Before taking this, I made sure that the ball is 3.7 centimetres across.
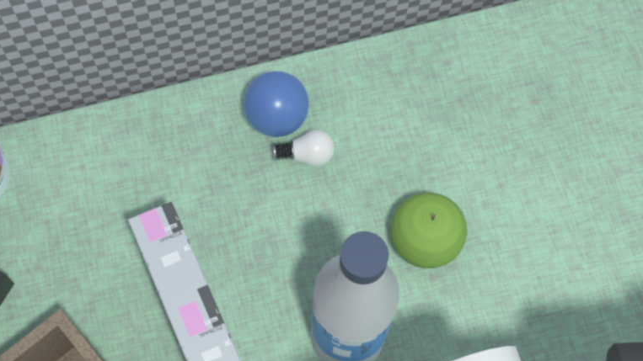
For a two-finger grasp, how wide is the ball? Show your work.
True size = 3.7 cm (from the question)
No estimate is needed, so the answer is 3.7 cm.
